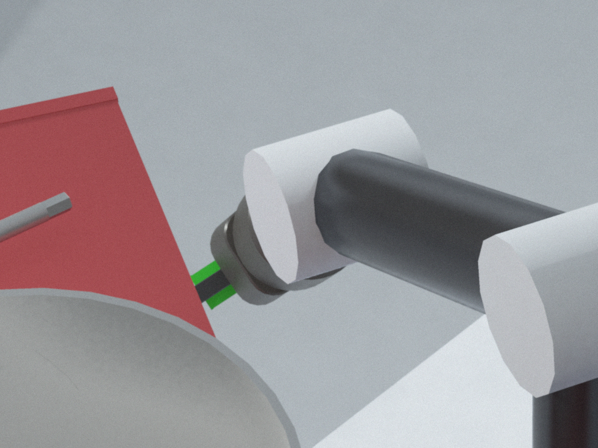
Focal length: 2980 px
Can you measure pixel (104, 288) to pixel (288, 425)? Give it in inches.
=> 8 in.
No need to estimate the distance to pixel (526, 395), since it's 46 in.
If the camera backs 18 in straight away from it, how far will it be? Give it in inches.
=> 64 in.
